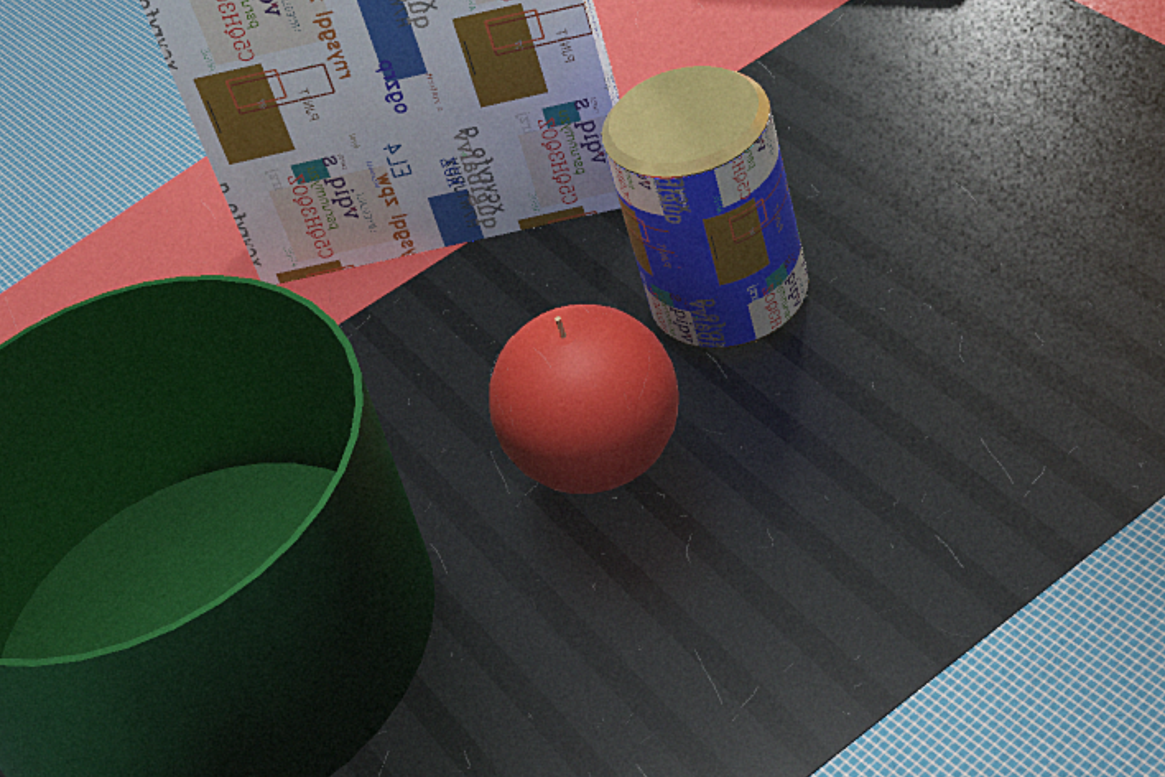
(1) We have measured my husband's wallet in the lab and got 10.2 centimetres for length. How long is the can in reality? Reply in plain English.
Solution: 12.6 centimetres.
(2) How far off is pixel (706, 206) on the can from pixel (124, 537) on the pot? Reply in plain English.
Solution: They're about 30 centimetres apart.
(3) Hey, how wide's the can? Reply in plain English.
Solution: Maybe 7.1 centimetres.
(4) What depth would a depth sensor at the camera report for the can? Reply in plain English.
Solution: Depth: 90.8 centimetres.
